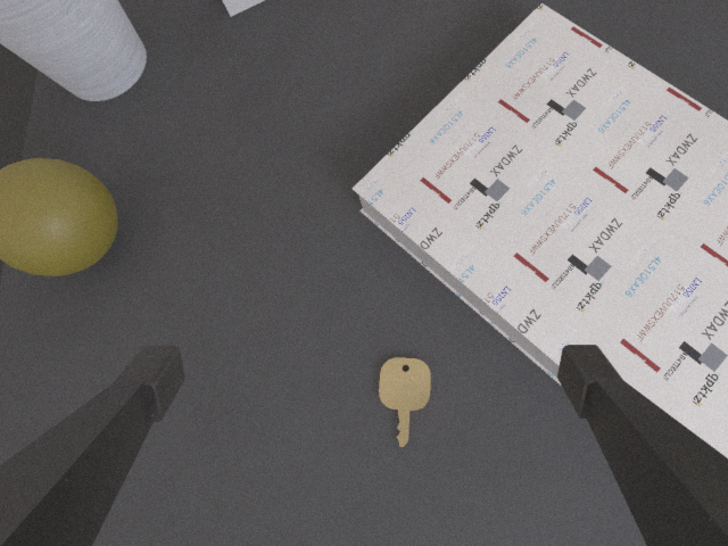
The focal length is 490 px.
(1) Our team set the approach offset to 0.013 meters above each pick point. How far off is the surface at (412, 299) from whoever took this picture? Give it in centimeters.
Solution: 28.5 cm
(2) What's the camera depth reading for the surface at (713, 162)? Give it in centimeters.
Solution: 25.1 cm
